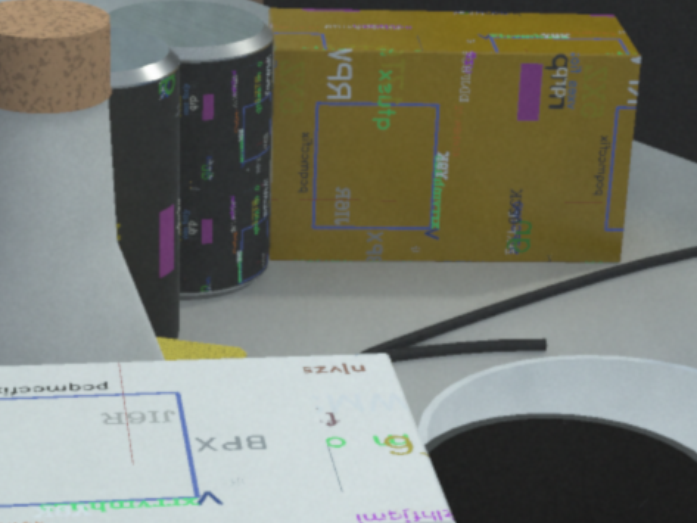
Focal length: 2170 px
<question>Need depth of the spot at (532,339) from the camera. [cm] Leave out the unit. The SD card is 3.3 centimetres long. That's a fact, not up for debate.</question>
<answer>87.7</answer>
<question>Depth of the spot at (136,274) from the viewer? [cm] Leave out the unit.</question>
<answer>83</answer>
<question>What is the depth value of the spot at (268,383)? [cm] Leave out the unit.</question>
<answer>42.2</answer>
